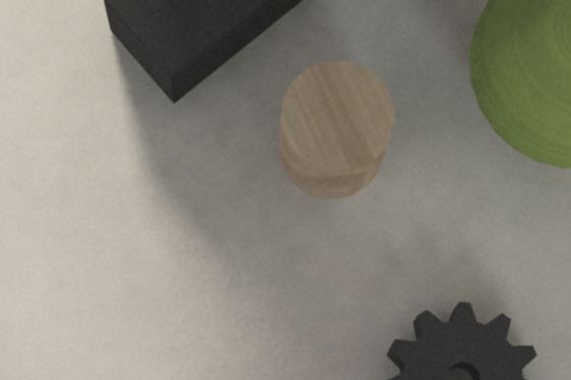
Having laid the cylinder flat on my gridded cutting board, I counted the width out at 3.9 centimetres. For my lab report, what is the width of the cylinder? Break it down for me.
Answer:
Physical span ≈ 3.9 cm (your figure)
Answer: 3.9 cm
